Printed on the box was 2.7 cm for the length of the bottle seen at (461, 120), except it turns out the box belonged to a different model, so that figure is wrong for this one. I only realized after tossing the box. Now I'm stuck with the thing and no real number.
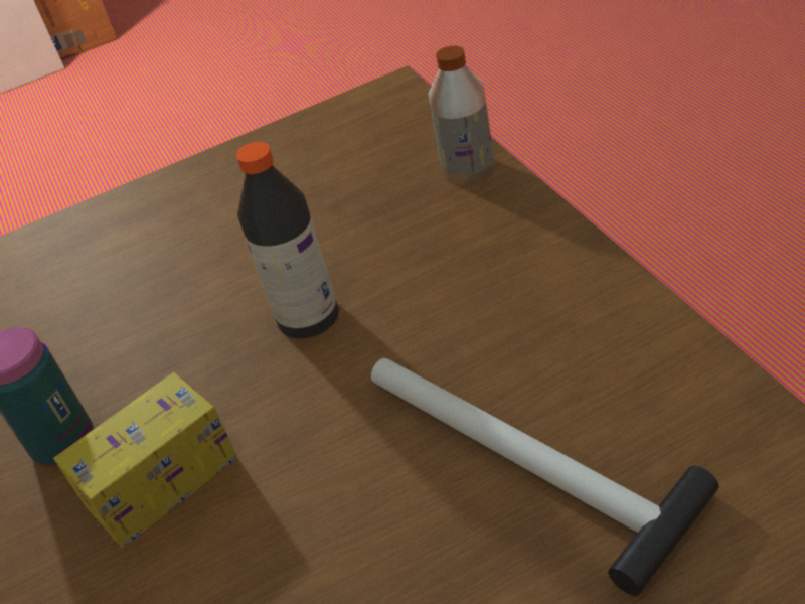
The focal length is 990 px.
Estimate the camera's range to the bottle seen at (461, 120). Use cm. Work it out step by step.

True span ≈ 15.6 cm
Opposite edges: (448, 46), (471, 184)
Span in the image = √((471 - 448)² + (184 - 46)²) = 140 px
Distance from the camera = focal length · true span / span in the image = 990 · 15.6 / 140 = 110.3 cm
